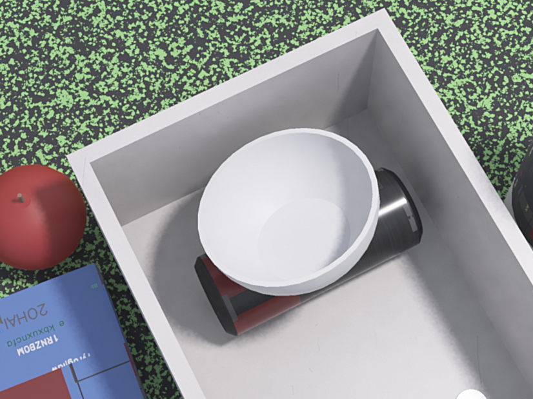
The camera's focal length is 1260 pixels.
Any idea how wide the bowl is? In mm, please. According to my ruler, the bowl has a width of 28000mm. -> It looks closer to 104mm, so I'd double-check that 28000mm.
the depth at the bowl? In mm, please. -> 749mm
